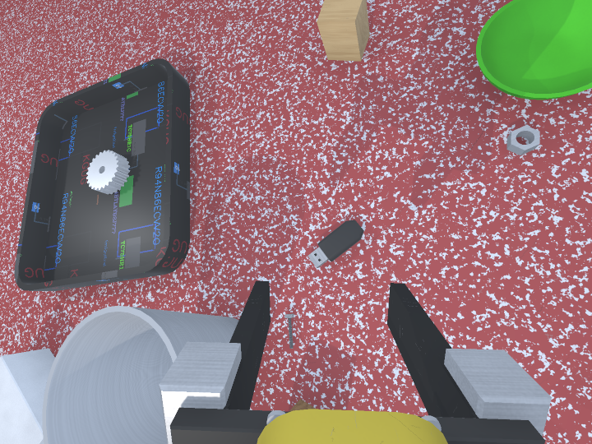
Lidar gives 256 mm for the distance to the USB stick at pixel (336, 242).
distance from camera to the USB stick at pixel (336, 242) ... 256 mm.
